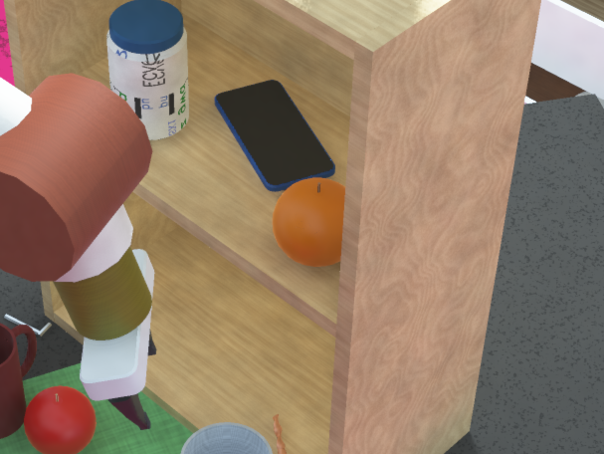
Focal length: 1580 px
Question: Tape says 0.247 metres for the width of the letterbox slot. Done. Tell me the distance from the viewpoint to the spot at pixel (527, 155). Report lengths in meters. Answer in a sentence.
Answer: The spot at pixel (527, 155) sits 2.025 metres from the camera.

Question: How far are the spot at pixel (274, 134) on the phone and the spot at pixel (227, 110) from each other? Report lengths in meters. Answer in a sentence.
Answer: A straight line from the spot at pixel (274, 134) on the phone to the spot at pixel (227, 110) would be 0.059 metres long.

